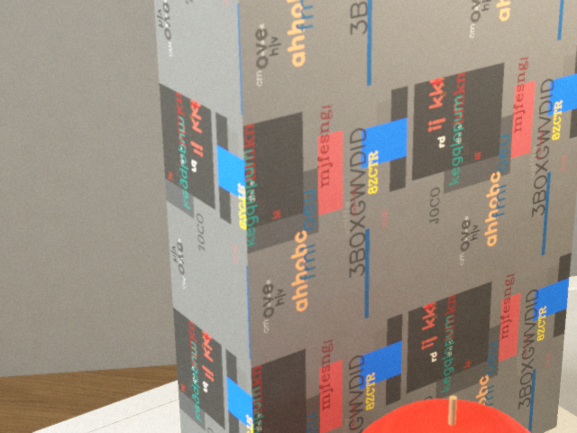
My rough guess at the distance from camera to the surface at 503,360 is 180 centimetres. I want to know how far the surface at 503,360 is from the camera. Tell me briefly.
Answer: Looks like 51.7 centimetres.
